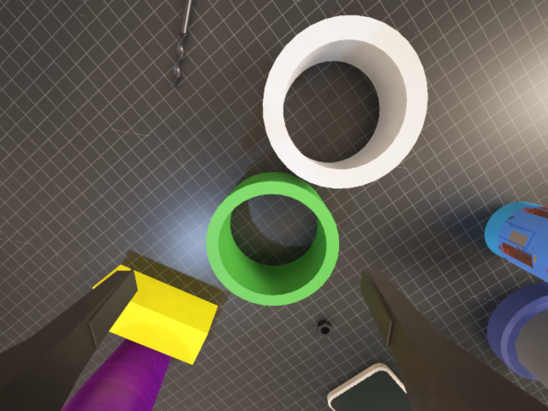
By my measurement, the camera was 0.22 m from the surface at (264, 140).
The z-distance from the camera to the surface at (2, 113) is 0.219 m.
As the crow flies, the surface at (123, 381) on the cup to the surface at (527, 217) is 0.322 m.
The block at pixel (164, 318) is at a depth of 0.218 m.
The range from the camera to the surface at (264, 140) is 0.22 m.
